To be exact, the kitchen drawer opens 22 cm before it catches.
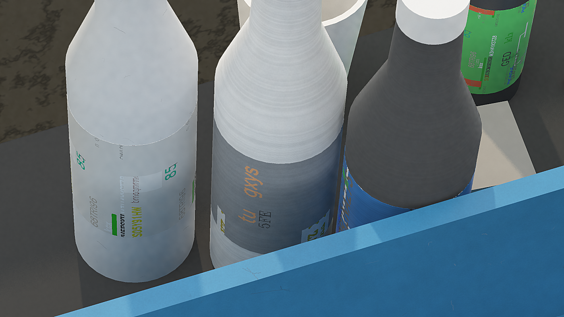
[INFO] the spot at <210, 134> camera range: 119.3 cm.
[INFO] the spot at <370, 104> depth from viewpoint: 100.9 cm.
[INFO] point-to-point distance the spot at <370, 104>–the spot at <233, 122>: 6.5 cm.
